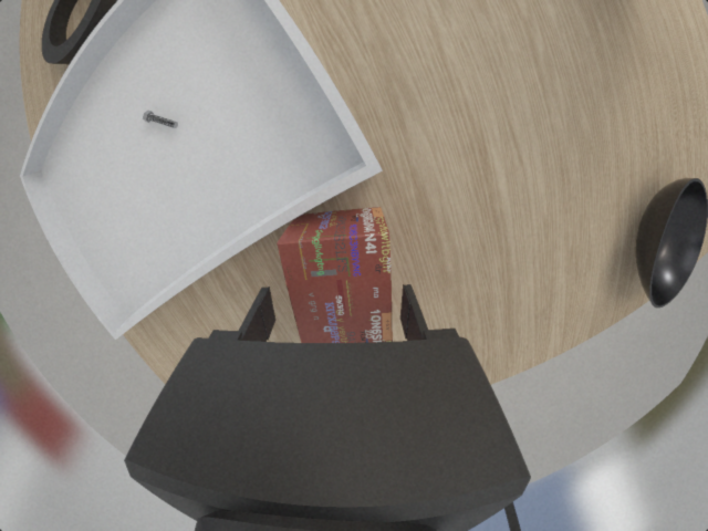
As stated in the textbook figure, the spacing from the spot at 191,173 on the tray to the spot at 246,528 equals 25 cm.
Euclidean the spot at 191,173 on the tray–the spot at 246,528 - 25 cm
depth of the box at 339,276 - 18 cm
